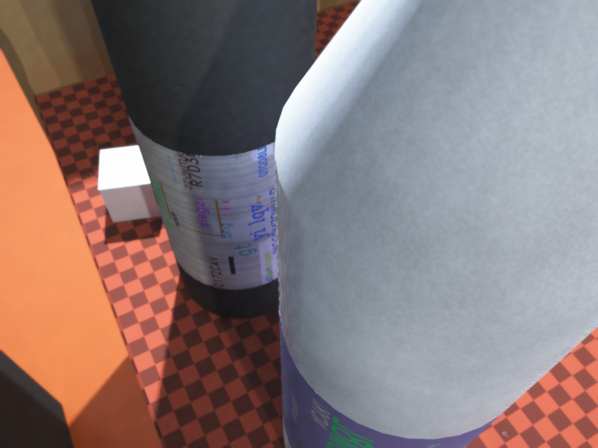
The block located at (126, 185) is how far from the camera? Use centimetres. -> 36.3
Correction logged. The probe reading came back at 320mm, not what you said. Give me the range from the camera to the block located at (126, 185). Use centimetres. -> 32
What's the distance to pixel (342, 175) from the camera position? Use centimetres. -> 8.4
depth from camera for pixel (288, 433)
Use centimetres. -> 22
